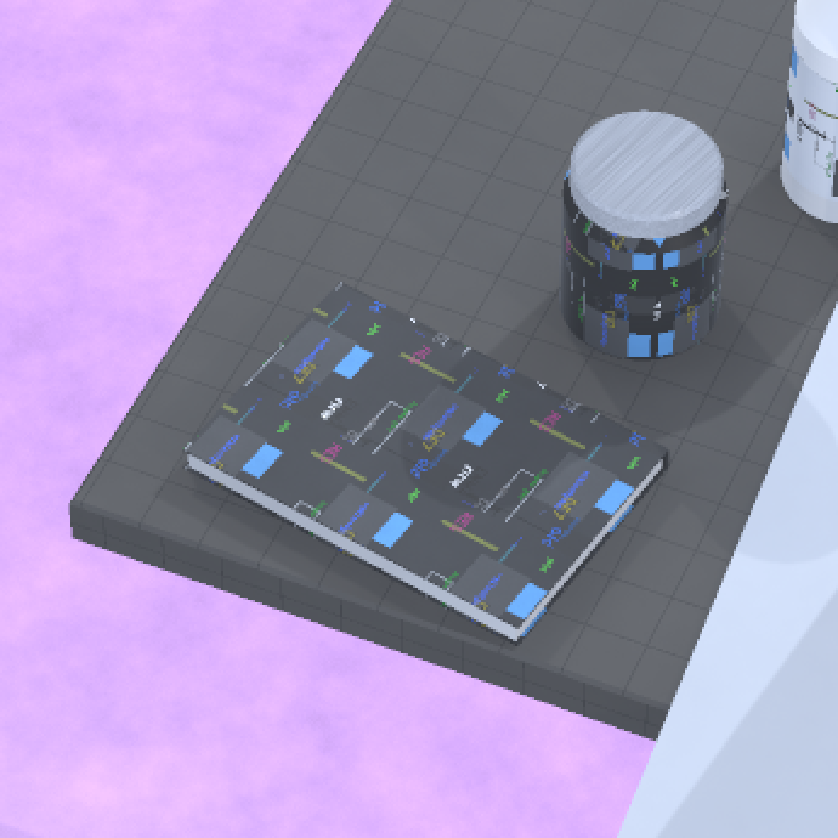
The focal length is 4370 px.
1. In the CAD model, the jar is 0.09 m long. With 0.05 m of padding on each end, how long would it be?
0.19 m.
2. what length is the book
0.14 m.
